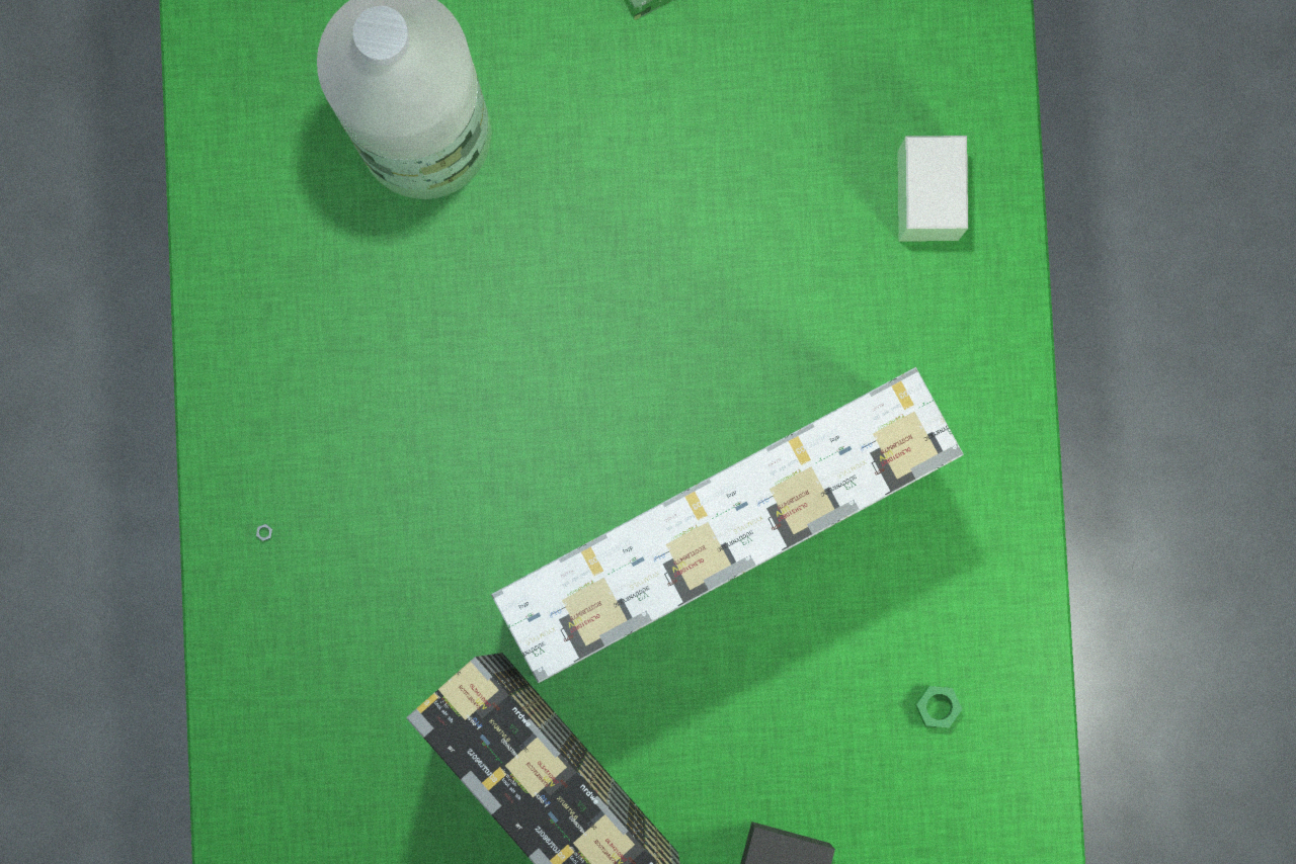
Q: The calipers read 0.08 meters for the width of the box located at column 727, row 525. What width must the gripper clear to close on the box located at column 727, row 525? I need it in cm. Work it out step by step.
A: Real size = 8.0 cm, as given
No estimate is needed, so the answer is 8.0 cm.
